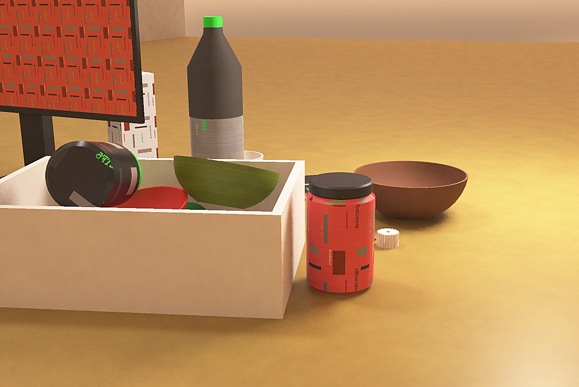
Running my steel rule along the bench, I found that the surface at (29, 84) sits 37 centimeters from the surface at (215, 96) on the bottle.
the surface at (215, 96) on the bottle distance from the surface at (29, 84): 37 centimeters.
